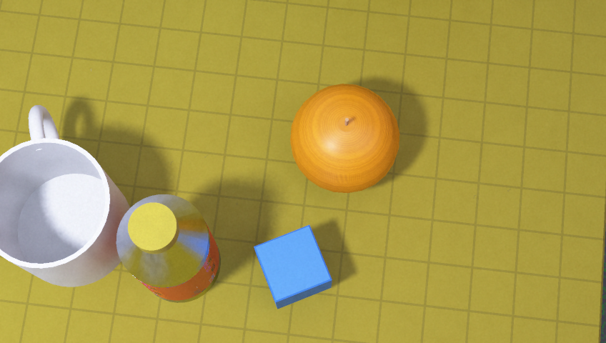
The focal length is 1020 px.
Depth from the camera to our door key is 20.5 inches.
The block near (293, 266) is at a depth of 28.1 inches.
